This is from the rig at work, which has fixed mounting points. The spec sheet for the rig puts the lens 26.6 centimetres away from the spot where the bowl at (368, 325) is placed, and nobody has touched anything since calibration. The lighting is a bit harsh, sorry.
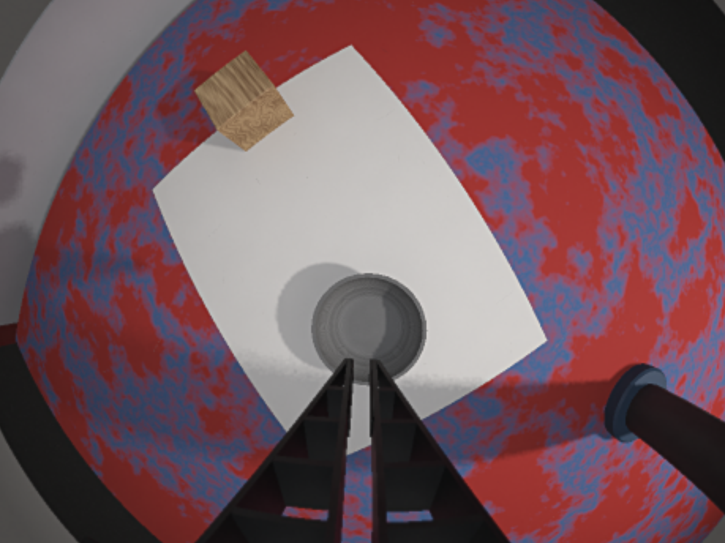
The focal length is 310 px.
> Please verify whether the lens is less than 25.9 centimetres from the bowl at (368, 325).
No
